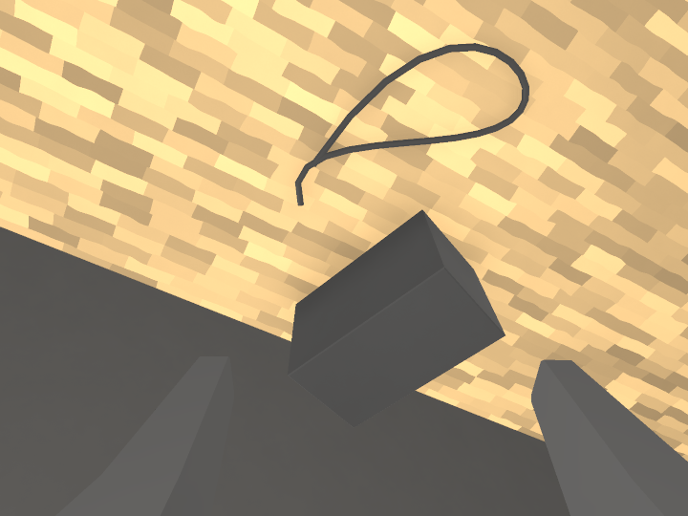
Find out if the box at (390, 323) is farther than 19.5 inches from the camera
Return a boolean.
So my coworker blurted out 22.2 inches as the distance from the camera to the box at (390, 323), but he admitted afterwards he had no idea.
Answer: False
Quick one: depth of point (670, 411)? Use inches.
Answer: 18 inches
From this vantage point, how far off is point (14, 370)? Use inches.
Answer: 22.3 inches
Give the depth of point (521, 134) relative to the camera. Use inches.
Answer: 12.7 inches
